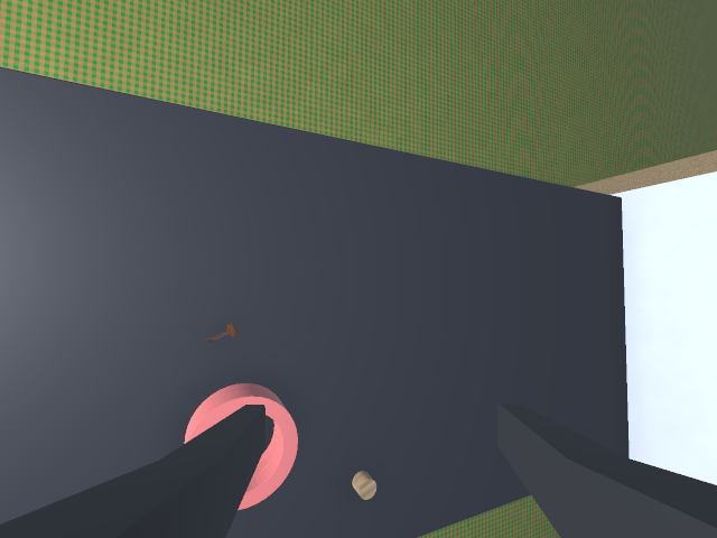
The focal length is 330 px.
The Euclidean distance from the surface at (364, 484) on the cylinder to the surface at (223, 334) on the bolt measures 25 cm.
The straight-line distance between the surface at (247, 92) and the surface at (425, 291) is 104 cm.
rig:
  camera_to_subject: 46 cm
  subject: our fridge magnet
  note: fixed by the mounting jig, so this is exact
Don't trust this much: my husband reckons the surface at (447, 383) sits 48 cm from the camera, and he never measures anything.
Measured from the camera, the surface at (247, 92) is 115 cm away.
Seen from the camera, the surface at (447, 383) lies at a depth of 49 cm.
